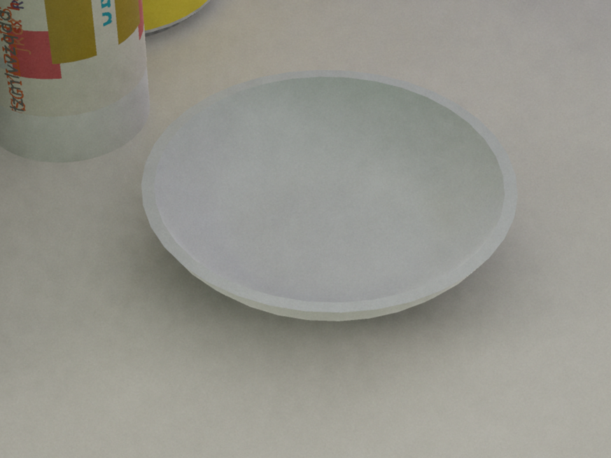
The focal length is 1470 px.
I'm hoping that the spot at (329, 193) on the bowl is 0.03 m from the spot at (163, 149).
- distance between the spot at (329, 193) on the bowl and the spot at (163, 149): 0.04 m
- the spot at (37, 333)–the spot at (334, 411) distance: 0.07 m
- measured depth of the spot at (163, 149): 0.35 m
